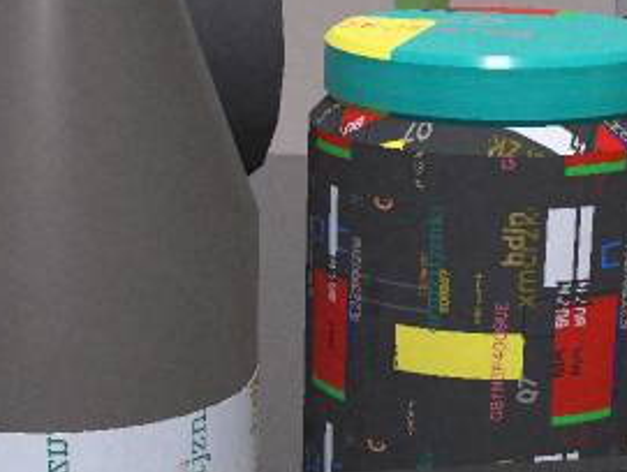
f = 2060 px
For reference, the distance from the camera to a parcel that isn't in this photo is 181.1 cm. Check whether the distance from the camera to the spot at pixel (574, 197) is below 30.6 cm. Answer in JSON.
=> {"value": false}
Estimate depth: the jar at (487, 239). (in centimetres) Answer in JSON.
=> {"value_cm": 44.4}
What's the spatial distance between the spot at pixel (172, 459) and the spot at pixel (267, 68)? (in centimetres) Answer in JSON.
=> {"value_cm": 10.4}
